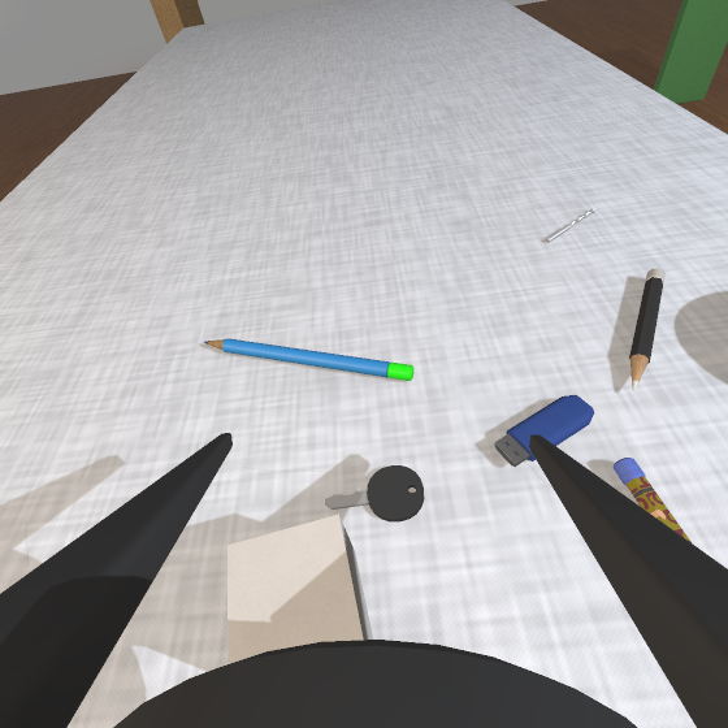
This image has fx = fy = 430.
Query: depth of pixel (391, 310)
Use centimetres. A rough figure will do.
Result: 29 centimeters or so.
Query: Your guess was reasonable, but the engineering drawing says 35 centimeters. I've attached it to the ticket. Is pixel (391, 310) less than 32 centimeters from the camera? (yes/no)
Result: no
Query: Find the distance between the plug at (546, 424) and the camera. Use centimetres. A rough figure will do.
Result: Depth: 25 centimeters.
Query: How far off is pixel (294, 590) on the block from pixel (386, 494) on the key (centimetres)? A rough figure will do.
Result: I get 8 centimeters.
